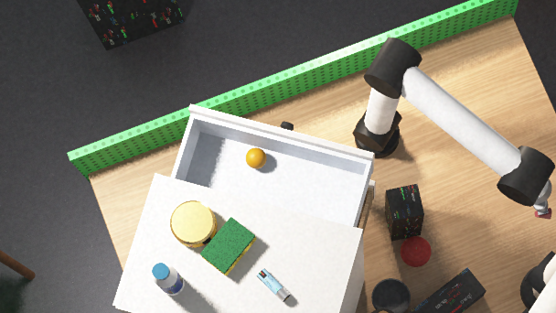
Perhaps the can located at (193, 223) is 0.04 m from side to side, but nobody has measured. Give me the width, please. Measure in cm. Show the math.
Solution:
Distance from the camera ~ 218.8 cm
Endpoints: (170, 223), (216, 223)
Span in the image = 216 - 170 = 46 px
Focal length ~ 1170 px
Actual span = distance from the camera * span in the image / focal length = 218.8 * 46 / 1170 = 8.6 cm
